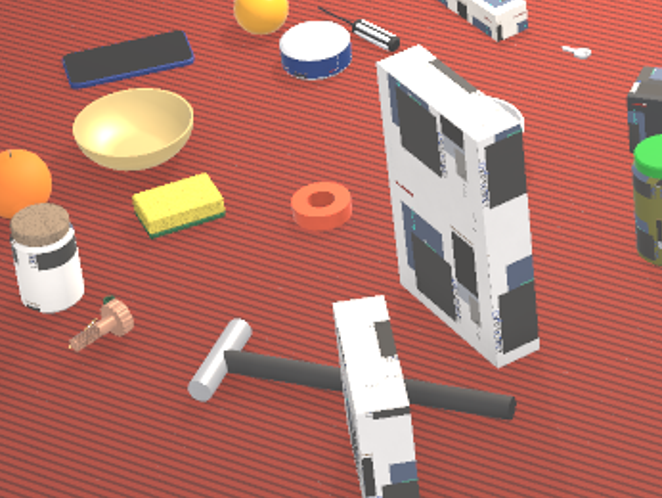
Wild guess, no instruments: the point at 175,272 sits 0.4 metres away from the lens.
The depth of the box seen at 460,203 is 3.36 metres.
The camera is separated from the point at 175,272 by 3.64 metres.
